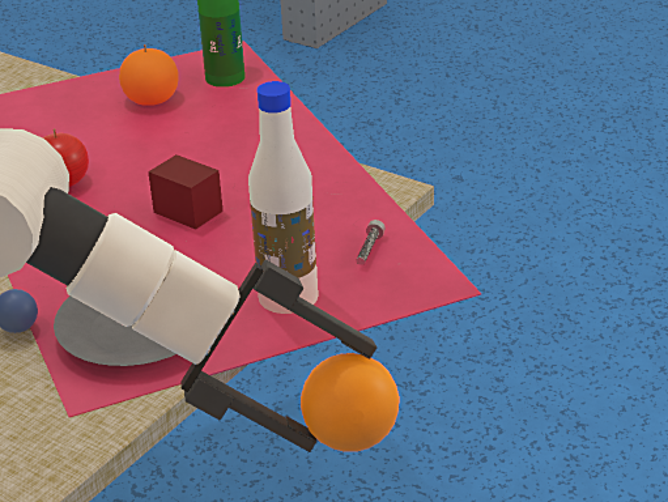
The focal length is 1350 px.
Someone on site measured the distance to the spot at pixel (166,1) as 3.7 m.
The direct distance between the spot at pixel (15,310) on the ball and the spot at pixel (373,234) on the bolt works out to 0.37 m.
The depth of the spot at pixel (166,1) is 3.7 m.
